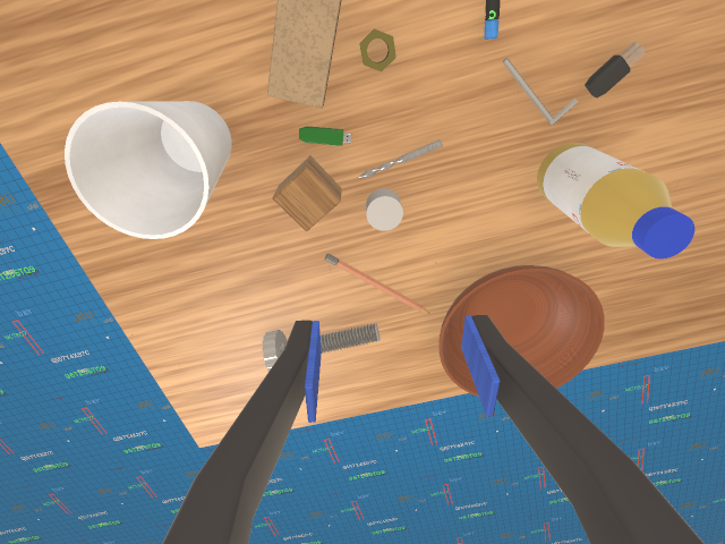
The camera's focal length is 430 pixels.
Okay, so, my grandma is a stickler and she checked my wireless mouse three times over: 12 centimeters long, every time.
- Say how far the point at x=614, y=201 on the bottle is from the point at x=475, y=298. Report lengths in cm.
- ~18.2 centimeters
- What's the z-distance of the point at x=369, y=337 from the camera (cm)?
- ~43.3 centimeters
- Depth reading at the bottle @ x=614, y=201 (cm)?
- ~28.8 centimeters
